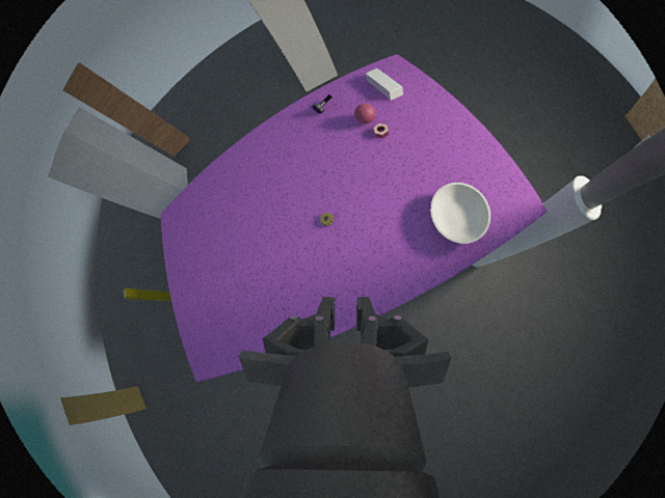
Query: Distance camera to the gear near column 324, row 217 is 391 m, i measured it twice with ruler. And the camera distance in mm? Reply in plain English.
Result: Roughly 391 millimetres. The 391 m figure must have the wrong number or unit.
